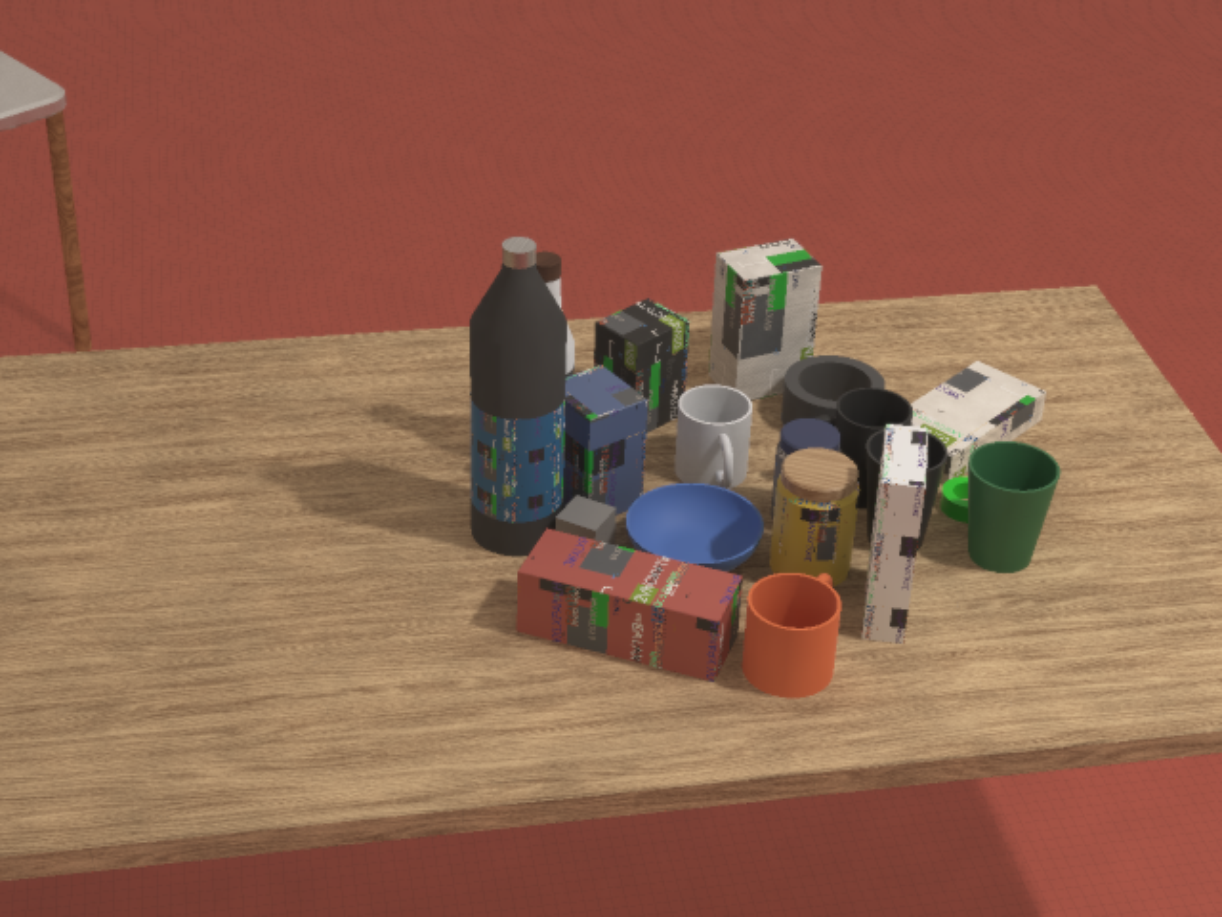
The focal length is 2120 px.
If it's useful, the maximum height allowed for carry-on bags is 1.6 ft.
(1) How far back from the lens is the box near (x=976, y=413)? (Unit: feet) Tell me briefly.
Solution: About 7.2 ft from the camera.
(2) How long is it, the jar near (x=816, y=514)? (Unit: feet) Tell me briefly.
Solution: Around 0.4 ft, longest side.
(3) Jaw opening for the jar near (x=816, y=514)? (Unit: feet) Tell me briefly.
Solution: Approximately 0.2 ft.
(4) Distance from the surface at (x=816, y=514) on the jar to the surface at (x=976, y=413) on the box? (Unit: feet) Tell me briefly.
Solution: My estimate is 1.1 ft.
